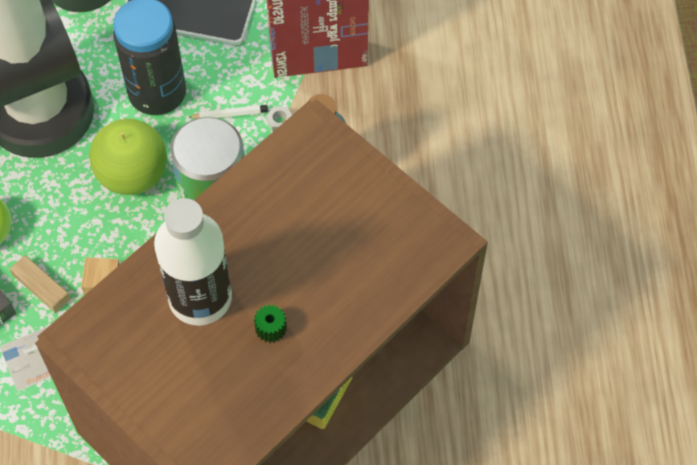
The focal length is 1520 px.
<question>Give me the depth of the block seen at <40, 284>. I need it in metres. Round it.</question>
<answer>Approx. 1.6 m</answer>
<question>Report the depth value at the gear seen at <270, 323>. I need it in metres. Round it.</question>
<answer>Approx. 1.3 m</answer>
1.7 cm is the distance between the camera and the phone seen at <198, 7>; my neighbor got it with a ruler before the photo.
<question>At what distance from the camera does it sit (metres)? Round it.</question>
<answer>Roughly 1.7 m. The 1.7 cm figure must have the wrong number or unit.</answer>
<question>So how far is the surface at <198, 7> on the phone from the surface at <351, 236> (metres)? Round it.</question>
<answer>Approx. 0.5 m</answer>
